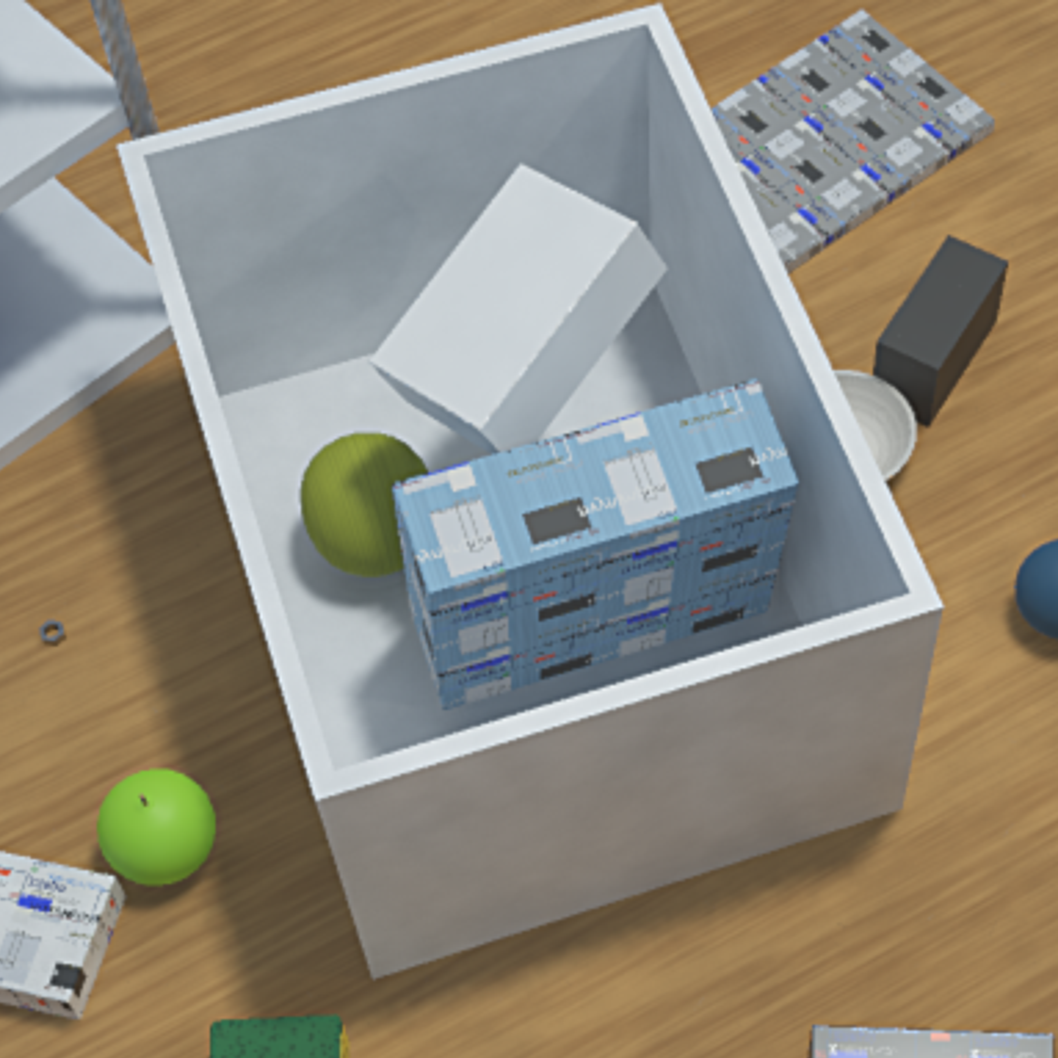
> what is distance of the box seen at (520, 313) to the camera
45.5 inches
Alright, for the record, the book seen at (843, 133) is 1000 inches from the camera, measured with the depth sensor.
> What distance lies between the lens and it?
I think there's been a mix-up: it looks like 58.1 inches, not 1000 inches.
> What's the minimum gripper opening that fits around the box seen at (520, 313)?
3.7 inches
